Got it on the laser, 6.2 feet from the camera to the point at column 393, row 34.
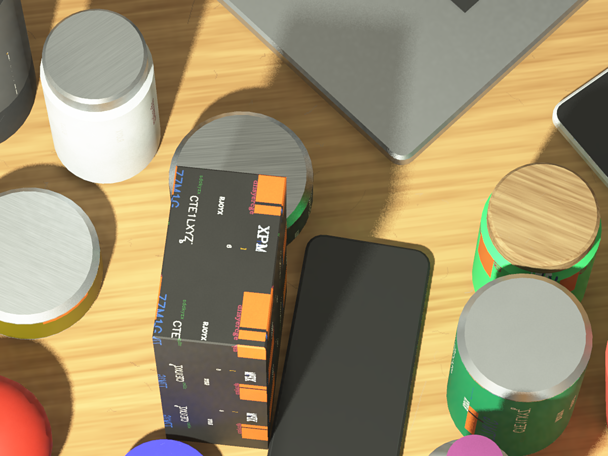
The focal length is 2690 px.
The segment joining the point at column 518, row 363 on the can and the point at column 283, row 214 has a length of 0.6 feet.
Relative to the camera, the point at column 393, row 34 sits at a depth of 6.2 feet.
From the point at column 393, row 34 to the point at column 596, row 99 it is 0.5 feet.
